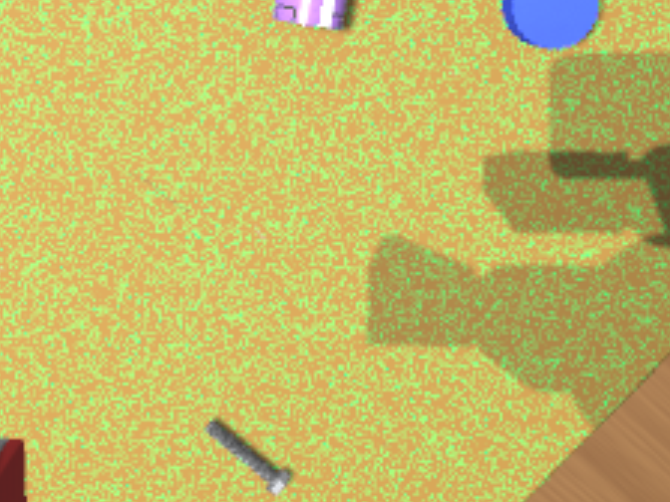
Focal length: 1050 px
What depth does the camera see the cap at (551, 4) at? 37.9 cm
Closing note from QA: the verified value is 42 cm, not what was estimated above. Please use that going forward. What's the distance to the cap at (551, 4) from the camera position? 42 cm
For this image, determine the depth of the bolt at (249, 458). 47.8 cm
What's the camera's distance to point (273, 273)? 46.6 cm
